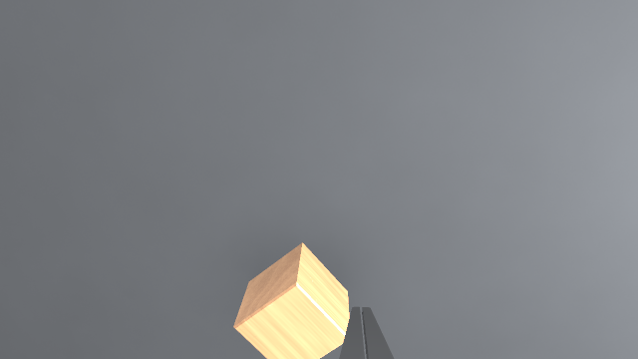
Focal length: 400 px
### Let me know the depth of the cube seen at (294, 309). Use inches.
7.2 inches

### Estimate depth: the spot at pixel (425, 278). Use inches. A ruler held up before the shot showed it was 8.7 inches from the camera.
8.7 inches

